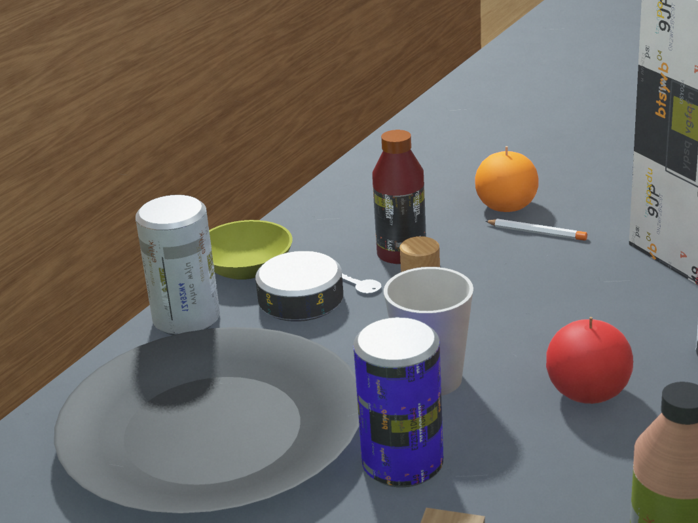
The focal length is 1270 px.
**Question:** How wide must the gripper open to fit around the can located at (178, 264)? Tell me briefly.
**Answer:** For the can located at (178, 264), the width is 6.4 centimetres.

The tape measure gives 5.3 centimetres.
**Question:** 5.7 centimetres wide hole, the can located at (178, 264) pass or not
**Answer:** yes

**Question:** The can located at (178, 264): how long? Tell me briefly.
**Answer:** The span of the can located at (178, 264) along its longest direction is 10.8 centimetres.

